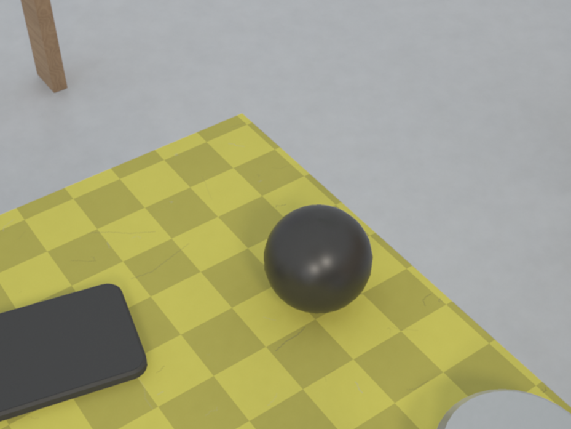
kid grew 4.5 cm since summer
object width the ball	6 cm
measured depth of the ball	50 cm
